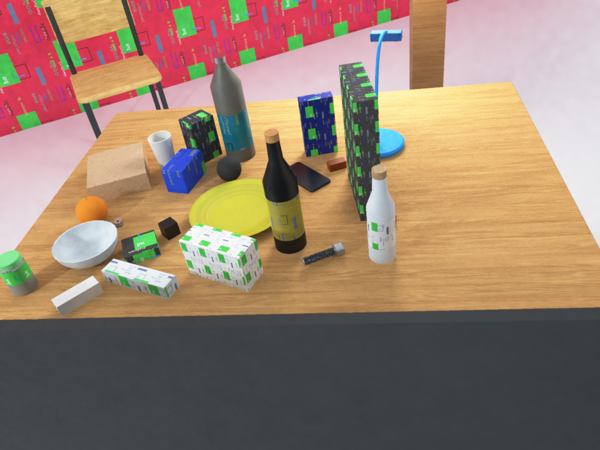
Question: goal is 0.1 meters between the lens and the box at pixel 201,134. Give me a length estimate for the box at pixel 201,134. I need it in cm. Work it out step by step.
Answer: Depth ≈ 159.4 cm
Edge pixels: (194, 112), (208, 161)
Span in the image = √((208 − 194)² + (161 − 112)²) = 51 px
Focal length ≈ 530 px
Actual span = depth × span in the image ÷ focal length = 159.4 × 51 ÷ 530 = 15.3 cm
